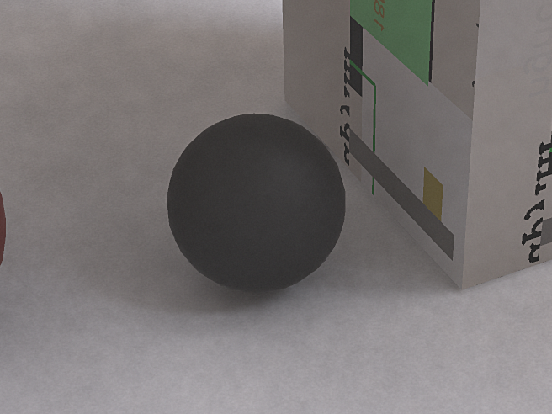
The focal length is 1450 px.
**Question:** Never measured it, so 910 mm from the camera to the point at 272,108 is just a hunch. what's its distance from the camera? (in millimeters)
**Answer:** 423 mm.

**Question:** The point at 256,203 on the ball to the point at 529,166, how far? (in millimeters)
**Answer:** 66 mm.

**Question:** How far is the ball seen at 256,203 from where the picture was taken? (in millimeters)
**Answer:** 327 mm.

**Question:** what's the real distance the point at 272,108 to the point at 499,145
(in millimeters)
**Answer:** 106 mm.

